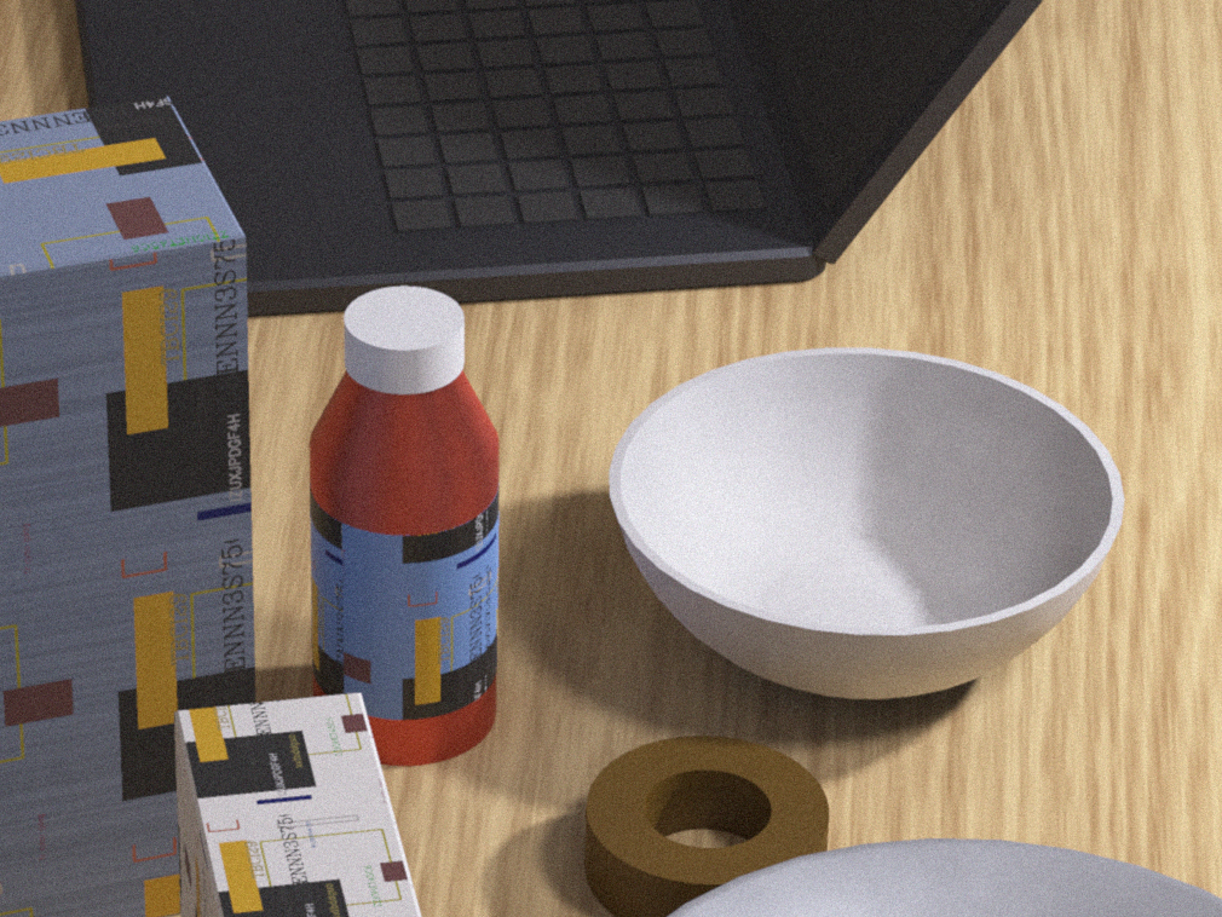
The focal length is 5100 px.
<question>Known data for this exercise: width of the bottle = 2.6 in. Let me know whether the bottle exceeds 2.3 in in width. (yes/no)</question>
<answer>Yes.</answer>
